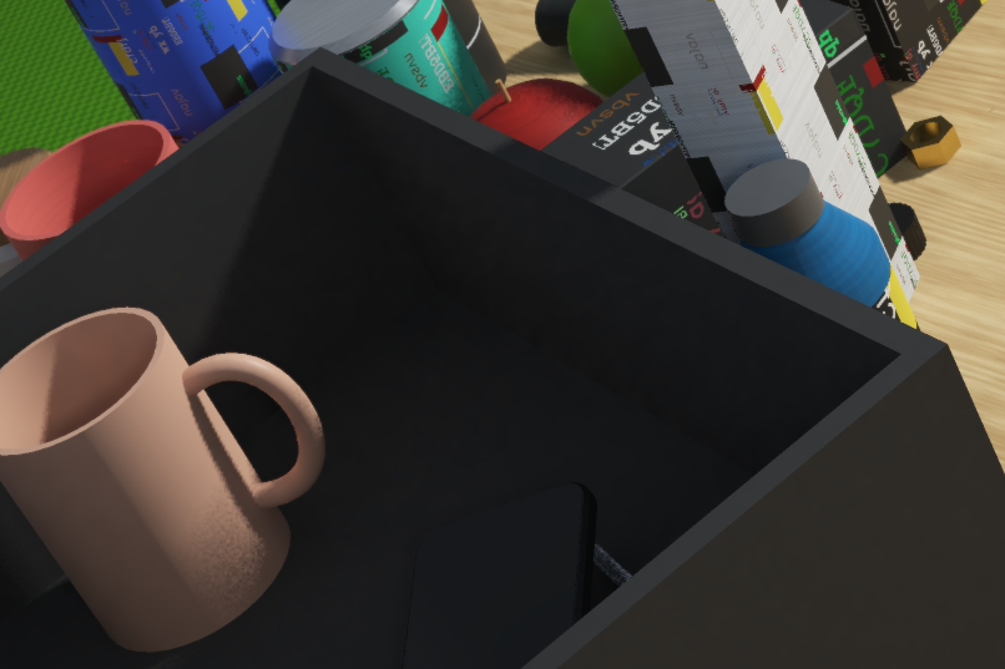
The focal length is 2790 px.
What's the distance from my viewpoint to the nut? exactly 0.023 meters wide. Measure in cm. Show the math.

True span ~ 2.3 cm (given)
Edges: (905, 151), (956, 134)
Apparent span = sqrt((956 - 905)**2 + (151 - 134)**2) = 54 px
Distance from the camera = focal length * true span / apparent span = 2790 * 2.3 / 54 = 118.8 cm
